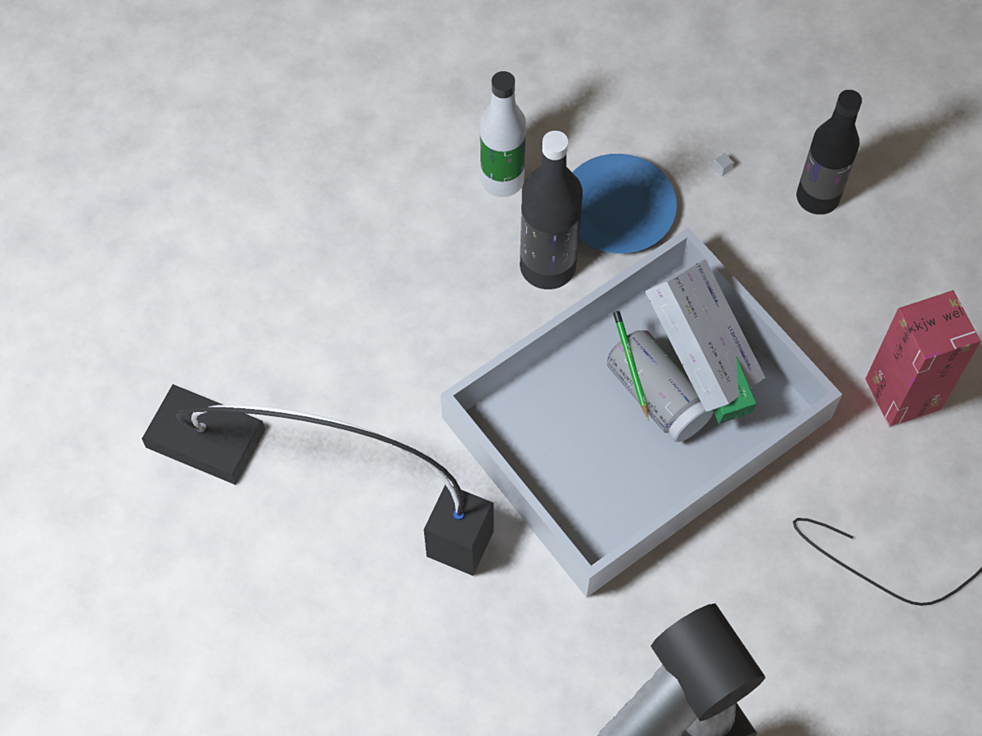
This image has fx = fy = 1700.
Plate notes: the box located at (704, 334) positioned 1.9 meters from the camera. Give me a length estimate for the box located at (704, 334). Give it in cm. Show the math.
Depth = 190.0 cm (from the question)
Endpoints: (674, 274), (737, 397)
Size in the image = sqrt((737 - 674)^2 + (397 - 274)^2) = 138 px
True size = depth * size in the image / focal length = 190.0 * 138 / 1700 = 15.4 cm
